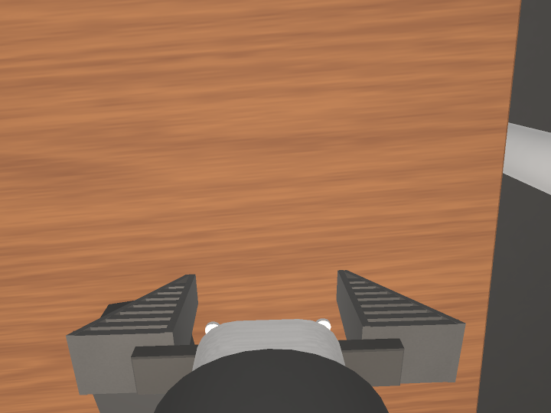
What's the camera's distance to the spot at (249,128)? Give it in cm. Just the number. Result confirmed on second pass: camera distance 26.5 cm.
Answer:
26.5
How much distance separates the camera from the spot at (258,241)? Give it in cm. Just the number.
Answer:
29.2
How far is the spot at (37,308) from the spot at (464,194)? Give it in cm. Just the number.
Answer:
32.3
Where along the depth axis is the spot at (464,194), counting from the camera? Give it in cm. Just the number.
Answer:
28.5
